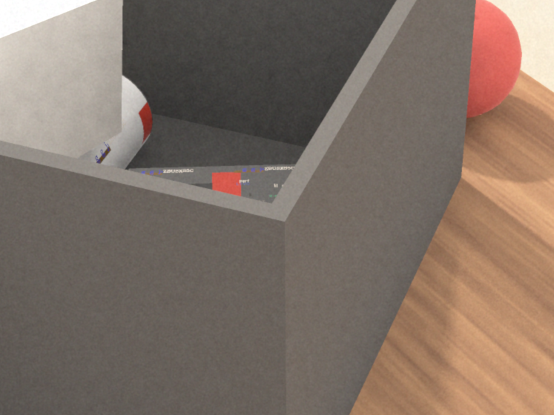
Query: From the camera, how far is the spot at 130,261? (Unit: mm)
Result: approx. 552 millimeters
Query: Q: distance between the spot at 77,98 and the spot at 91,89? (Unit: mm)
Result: approx. 14 millimeters
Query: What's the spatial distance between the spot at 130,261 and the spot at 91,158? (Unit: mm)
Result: approx. 206 millimeters
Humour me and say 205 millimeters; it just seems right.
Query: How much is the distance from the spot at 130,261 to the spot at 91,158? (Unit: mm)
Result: approx. 206 millimeters
